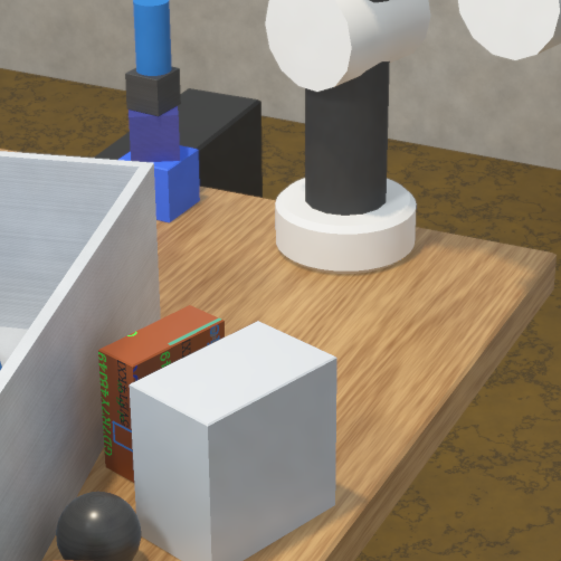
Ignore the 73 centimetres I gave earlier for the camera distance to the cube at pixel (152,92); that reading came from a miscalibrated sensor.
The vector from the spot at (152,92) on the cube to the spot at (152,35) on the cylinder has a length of 4 centimetres.
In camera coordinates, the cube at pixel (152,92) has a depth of 125 centimetres.
